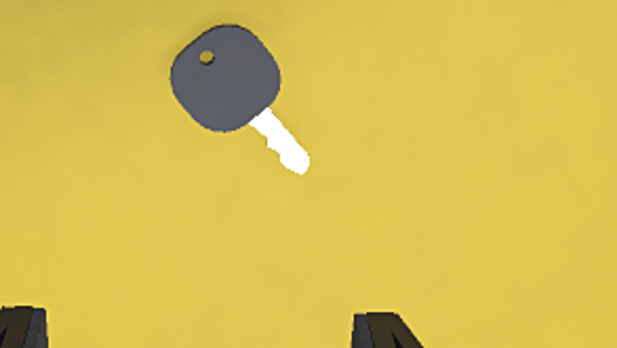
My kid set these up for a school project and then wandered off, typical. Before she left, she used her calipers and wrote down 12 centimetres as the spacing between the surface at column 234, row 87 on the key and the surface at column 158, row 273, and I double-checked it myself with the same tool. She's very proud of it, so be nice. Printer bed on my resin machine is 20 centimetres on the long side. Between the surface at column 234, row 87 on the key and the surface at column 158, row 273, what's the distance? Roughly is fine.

It's 12 centimetres.

